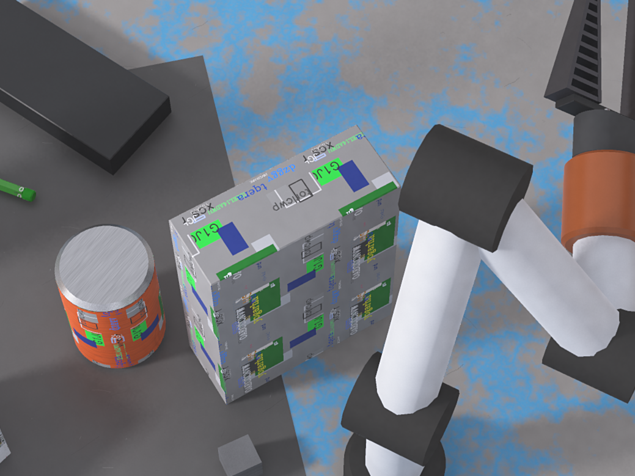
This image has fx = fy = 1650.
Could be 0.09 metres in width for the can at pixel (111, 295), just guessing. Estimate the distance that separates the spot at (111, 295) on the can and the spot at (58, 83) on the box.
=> 0.27 metres.
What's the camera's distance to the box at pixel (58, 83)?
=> 1.4 metres.
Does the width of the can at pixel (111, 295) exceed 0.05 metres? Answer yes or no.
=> Yes.
